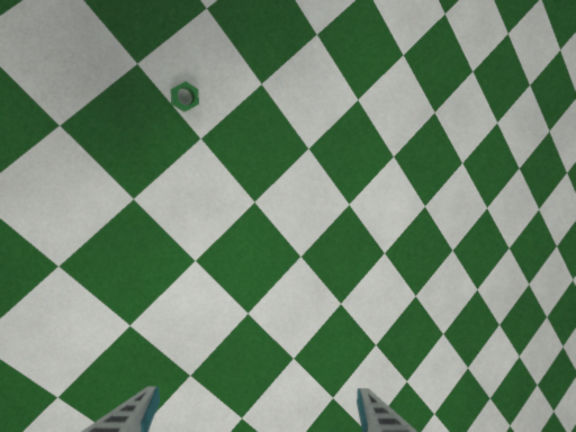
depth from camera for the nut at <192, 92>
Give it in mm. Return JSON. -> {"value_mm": 222}
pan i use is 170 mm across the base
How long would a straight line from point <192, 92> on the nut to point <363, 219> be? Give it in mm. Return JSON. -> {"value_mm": 137}
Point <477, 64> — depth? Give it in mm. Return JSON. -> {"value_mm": 318}
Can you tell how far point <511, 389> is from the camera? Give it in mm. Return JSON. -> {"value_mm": 391}
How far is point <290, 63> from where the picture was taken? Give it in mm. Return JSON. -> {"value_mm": 250}
